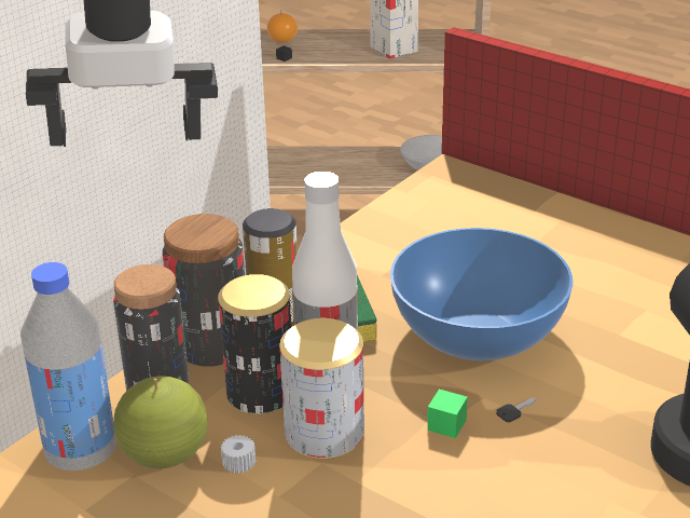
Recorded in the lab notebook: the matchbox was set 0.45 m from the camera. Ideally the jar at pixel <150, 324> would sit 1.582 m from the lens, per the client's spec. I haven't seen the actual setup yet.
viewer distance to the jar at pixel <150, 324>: 1.097 m.
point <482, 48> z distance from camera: 1.505 m.
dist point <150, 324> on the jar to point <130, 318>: 0.018 m.
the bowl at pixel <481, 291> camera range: 1.301 m.
